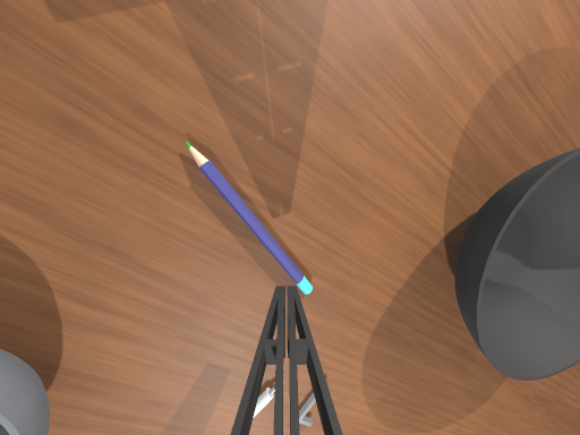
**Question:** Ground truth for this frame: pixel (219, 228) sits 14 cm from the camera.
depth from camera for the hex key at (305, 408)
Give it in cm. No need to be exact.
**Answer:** roughly 18 cm

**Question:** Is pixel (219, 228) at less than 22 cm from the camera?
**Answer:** yes

